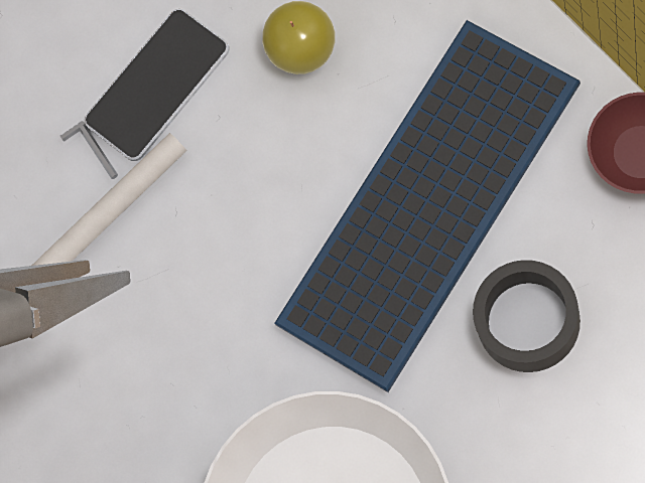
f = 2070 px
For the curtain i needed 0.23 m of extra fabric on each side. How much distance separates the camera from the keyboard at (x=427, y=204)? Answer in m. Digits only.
2.01
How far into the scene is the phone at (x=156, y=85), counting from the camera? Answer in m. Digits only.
2.09
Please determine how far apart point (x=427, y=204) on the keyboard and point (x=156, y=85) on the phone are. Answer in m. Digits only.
0.31
